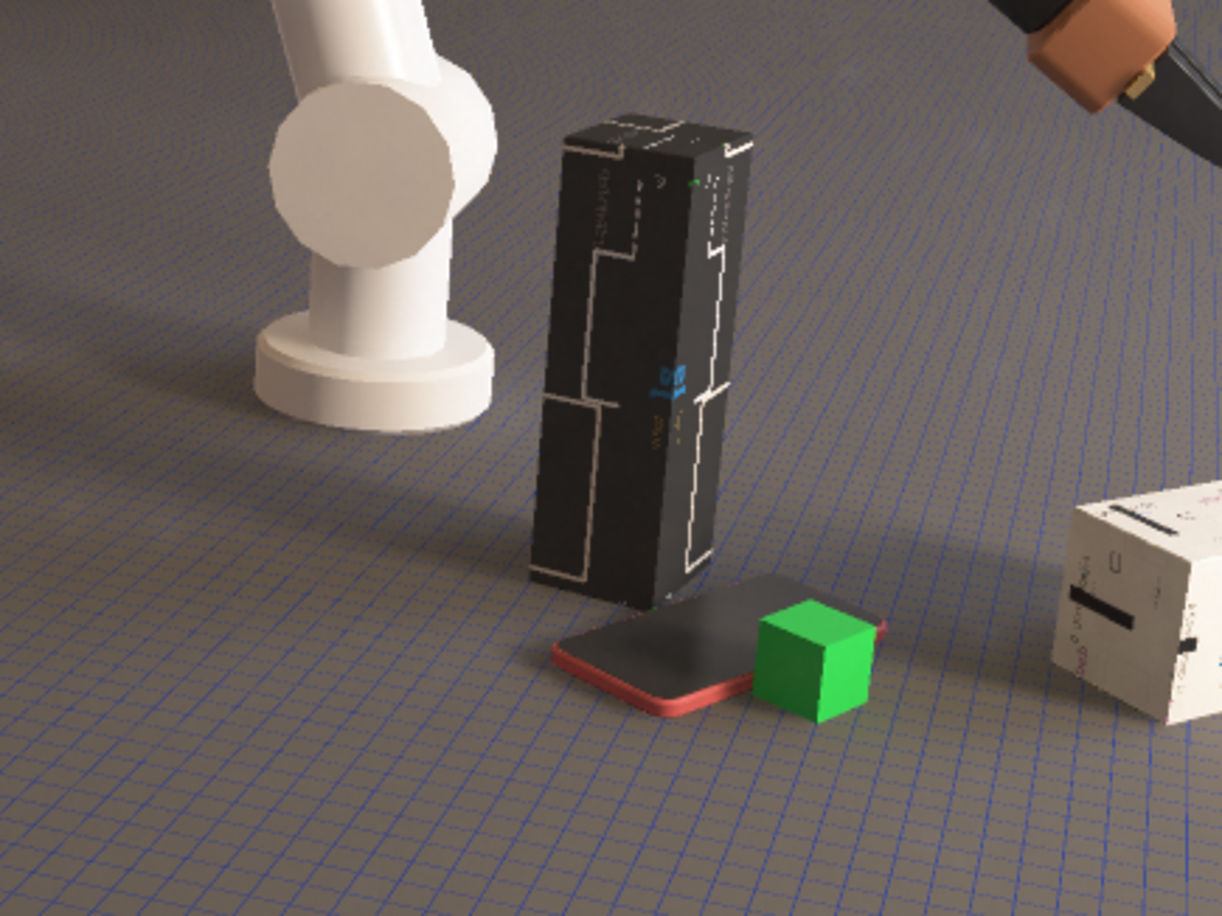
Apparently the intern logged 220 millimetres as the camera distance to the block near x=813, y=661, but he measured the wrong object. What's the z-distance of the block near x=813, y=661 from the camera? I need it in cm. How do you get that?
Real size ≈ 4.6 cm
Opposite edges: (758, 654), (869, 668)
Size in pixels = √((869 − 758)² + (668 − 654)²) = 112 px
Focal length ≈ 2350 px
Depth = focal length × real size / size in pixels = 2350 × 4.6 / 112 = 96.5 cm
